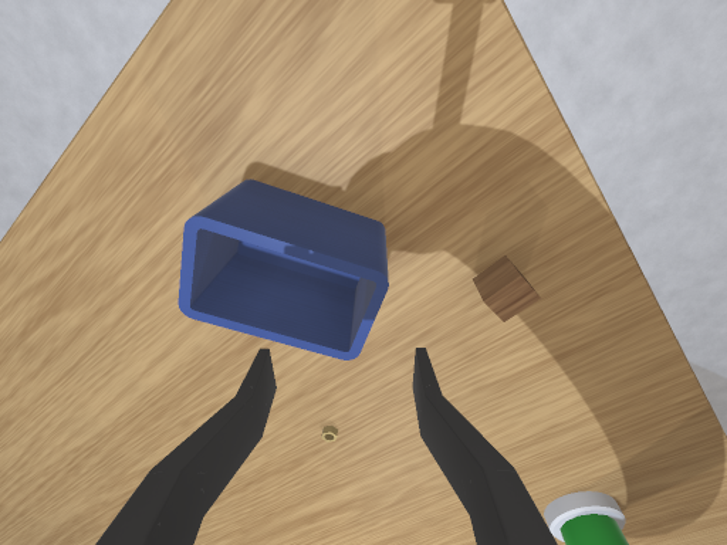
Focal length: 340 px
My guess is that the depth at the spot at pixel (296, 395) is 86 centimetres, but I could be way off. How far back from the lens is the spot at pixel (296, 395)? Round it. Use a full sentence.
The spot at pixel (296, 395) is at a depth of 35 centimetres.
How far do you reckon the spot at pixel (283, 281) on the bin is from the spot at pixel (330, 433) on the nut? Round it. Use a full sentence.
In the real scene, the spot at pixel (283, 281) on the bin and the spot at pixel (330, 433) on the nut are separated by 20 centimetres, point to point.
